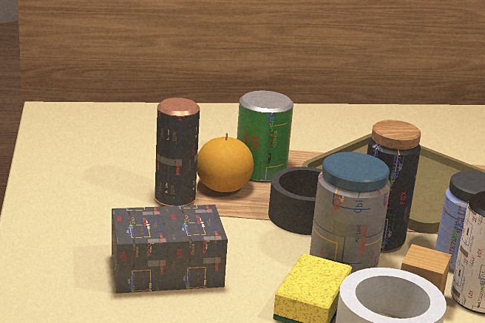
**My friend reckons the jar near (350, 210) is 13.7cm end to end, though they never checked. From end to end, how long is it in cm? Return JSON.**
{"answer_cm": 12.5}

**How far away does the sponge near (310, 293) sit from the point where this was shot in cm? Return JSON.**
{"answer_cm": 90.4}

